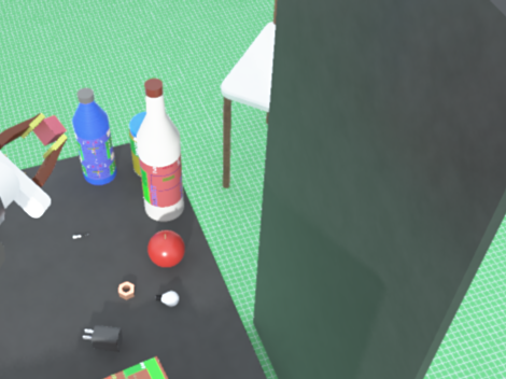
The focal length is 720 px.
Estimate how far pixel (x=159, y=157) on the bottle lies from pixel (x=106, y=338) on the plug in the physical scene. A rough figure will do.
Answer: 13 inches
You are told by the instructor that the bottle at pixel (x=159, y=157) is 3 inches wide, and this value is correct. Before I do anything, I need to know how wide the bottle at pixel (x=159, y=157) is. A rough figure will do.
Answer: 3 inches
